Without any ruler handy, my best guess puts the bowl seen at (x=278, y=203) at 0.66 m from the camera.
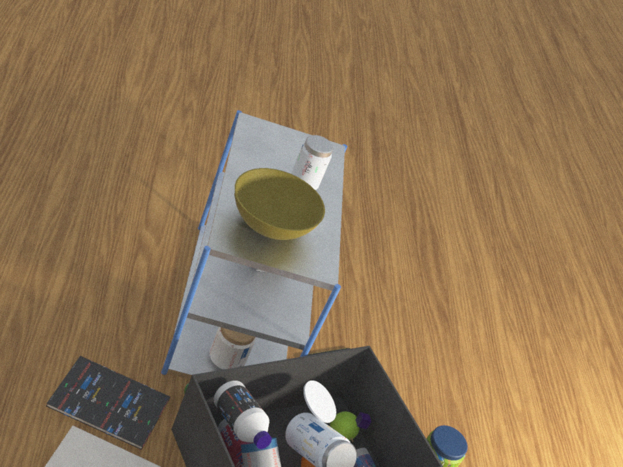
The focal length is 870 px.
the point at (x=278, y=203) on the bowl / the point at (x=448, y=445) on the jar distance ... 0.6 m
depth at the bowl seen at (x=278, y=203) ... 1.72 m
